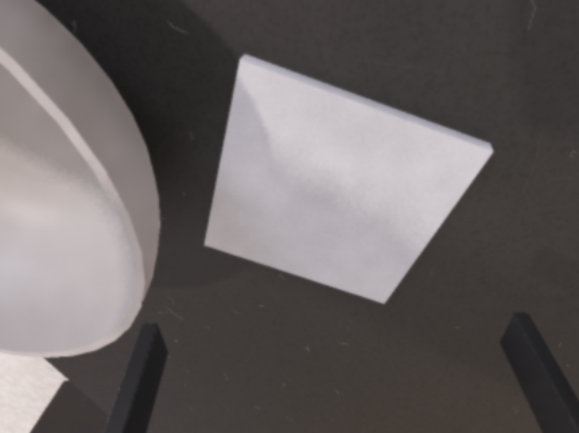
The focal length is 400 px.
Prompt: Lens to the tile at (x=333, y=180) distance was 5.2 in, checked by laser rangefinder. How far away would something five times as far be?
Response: 26 in

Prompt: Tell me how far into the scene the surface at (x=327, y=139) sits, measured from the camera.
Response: about 4.8 in

